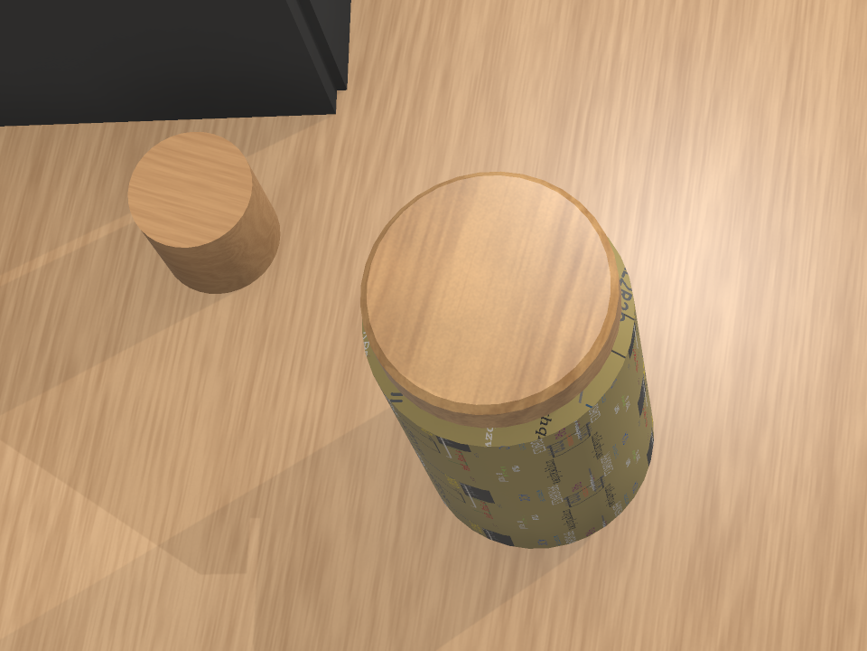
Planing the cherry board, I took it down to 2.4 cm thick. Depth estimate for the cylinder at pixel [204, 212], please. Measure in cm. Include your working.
Real size ≈ 3.8 cm
Edges: (155, 249), (255, 176)
Size in pixels = √((255 − 155)² + (249 − 176)²) = 124 px
Focal length ≈ 2020 px
Distance from the camera = focal length × real size / size in pixels = 2020 × 3.8 / 124 = 61.9 cm
